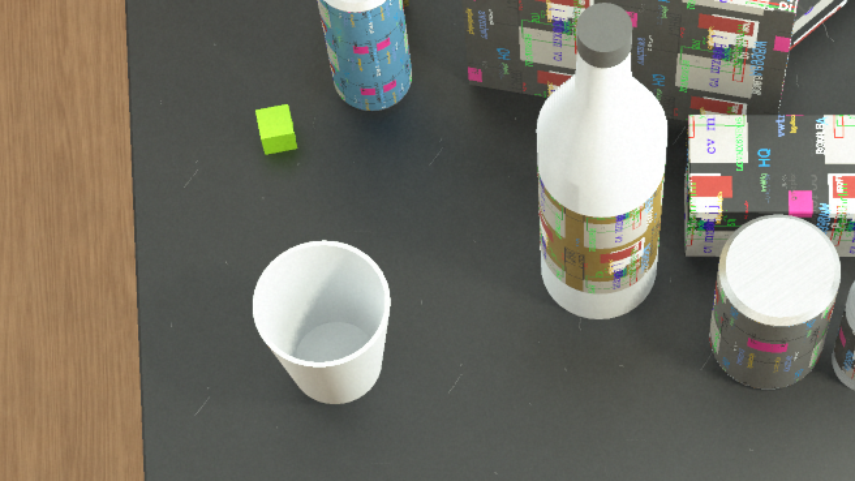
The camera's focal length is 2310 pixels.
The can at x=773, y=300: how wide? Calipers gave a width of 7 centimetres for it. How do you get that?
Actual size = 7.0 cm, as given
Answer: 7.0 cm
